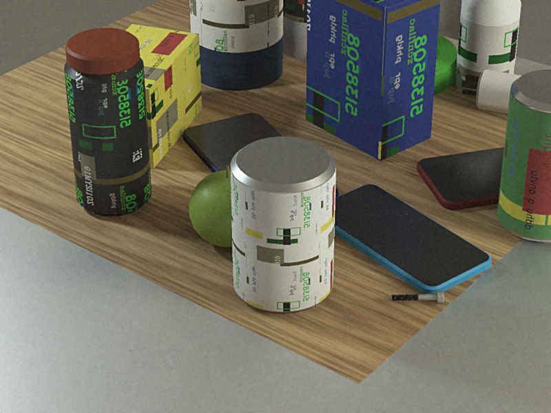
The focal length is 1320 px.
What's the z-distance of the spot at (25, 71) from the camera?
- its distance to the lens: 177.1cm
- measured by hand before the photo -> 177.1cm
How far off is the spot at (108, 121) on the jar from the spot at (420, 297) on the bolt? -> 37.5cm
